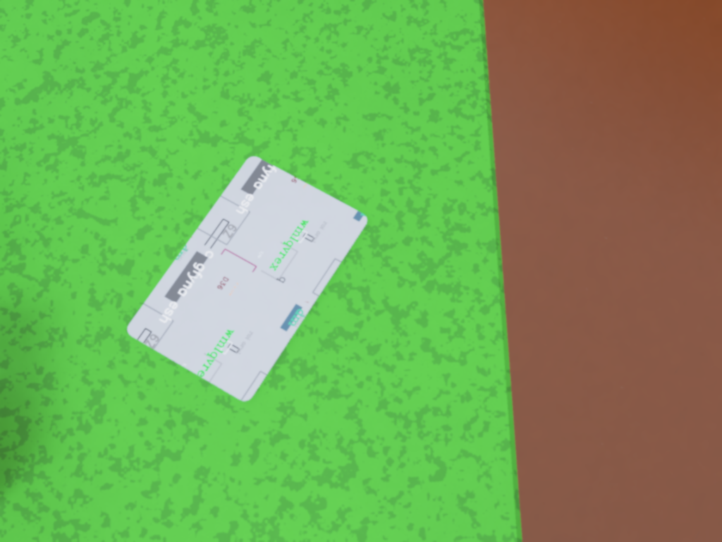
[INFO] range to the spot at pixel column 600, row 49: 147.1 centimetres
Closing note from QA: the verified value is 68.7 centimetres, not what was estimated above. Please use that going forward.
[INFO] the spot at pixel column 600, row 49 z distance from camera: 68.7 centimetres
